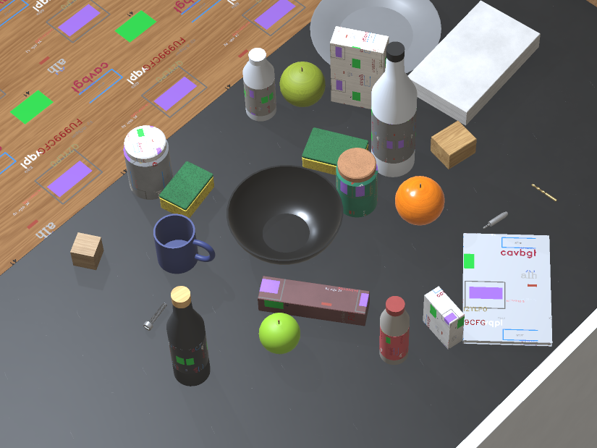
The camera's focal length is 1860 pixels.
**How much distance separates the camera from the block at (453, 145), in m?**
3.21 meters

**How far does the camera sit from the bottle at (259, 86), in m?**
3.22 meters

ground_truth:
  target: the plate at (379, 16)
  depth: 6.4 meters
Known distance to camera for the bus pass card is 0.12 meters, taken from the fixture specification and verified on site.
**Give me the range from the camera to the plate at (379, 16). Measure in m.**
6.4 meters

